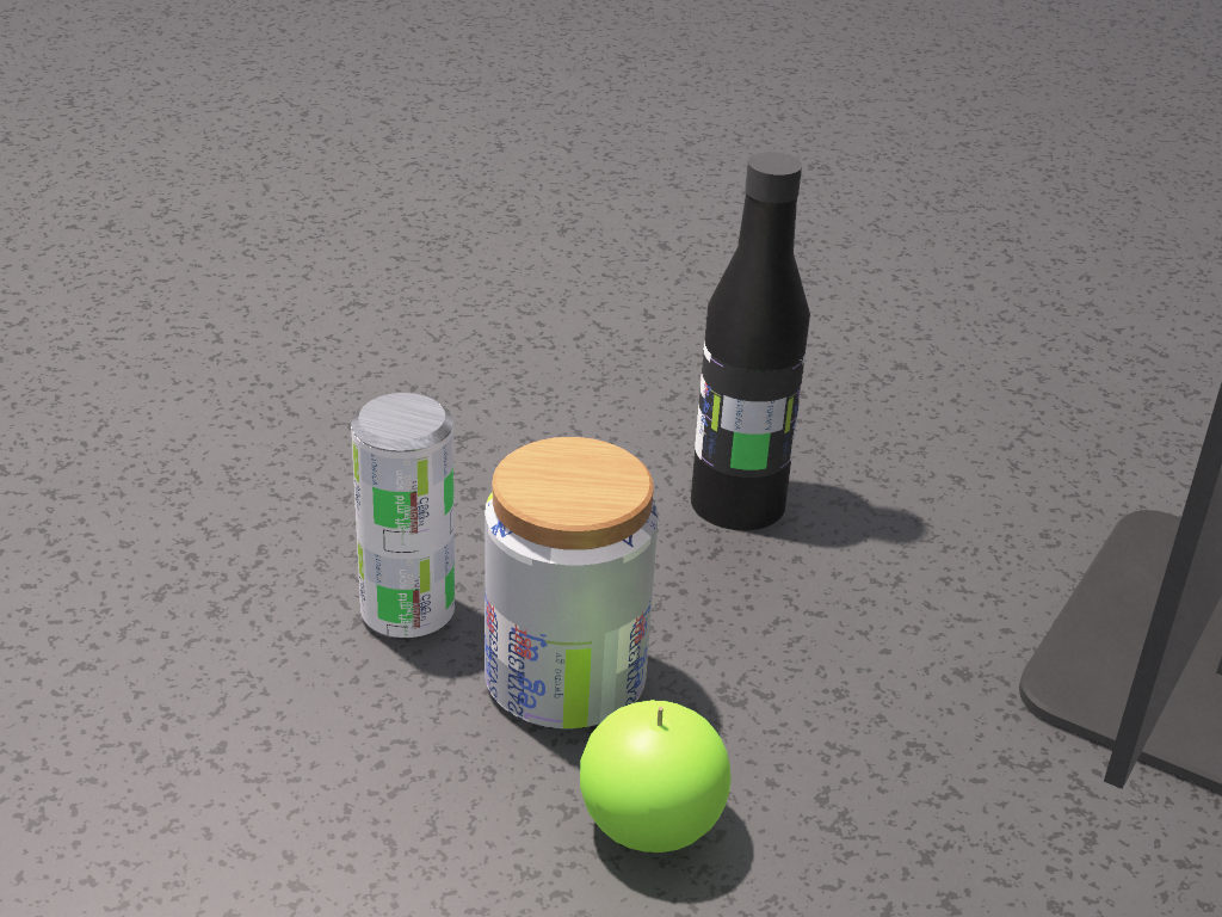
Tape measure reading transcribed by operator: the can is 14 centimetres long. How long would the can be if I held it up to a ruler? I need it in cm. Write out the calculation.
True size = 14.0 cm (as stated)
So the length is 14.0 cm.
